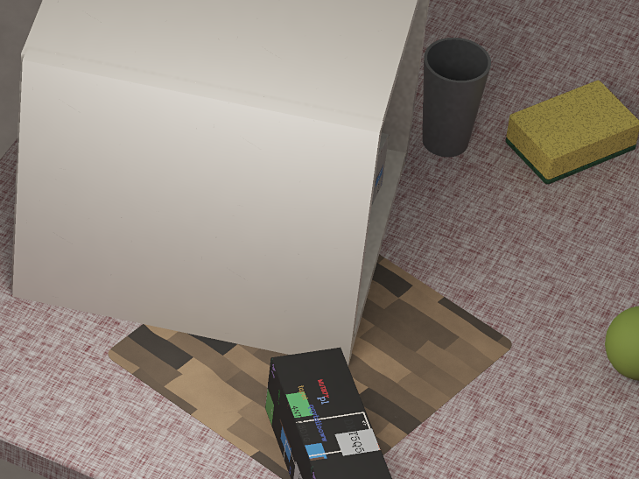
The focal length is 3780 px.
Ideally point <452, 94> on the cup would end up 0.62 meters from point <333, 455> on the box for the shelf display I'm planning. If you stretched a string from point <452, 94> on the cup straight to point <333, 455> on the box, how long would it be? 0.47 meters
